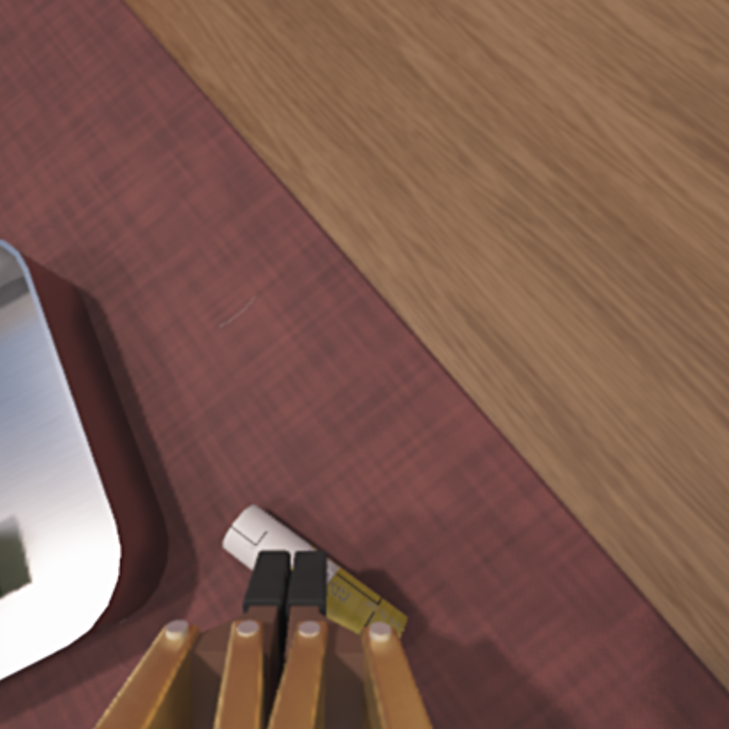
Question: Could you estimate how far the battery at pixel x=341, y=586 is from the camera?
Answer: 153 millimetres

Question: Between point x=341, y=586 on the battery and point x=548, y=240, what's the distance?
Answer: 926 millimetres

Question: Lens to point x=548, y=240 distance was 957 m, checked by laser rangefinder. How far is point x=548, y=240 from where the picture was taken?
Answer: It looks closer to 957 millimetres, so I'd double-check that 957 m.

